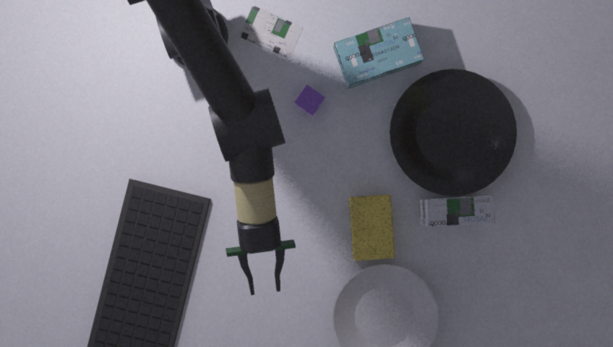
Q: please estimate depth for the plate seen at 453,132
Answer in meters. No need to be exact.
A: It's about 2.1 metres away.
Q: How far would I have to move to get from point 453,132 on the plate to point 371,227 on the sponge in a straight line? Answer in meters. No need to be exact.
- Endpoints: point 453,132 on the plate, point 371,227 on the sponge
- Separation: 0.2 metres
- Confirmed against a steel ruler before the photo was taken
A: 0.2 metres, as you mentioned.
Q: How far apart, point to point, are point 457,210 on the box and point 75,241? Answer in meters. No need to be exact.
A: Straight line: 0.6 metres.
